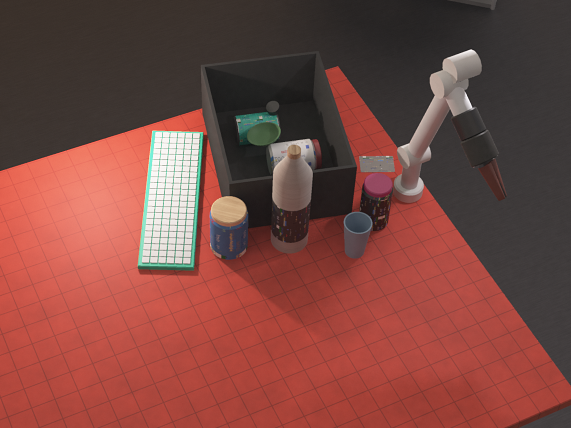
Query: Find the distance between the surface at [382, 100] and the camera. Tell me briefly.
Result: Looks like 4.17 m.
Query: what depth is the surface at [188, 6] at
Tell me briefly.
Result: Close to 4.46 m.
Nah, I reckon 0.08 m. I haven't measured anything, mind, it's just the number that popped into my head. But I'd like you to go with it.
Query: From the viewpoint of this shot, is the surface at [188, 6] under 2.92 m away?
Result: Nope.
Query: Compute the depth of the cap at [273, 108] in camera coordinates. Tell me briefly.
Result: Close to 2.98 m.
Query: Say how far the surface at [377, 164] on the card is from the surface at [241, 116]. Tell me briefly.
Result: Just about 0.36 m.
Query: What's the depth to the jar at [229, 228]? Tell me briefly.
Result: 2.7 m from the camera.
